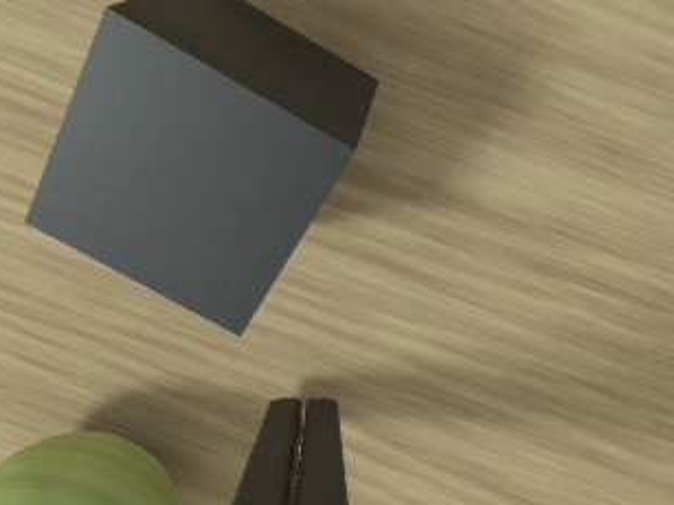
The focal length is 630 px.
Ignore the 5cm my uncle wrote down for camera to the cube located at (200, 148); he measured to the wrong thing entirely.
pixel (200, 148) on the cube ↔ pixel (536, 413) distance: 8cm.
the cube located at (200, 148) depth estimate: 7cm.
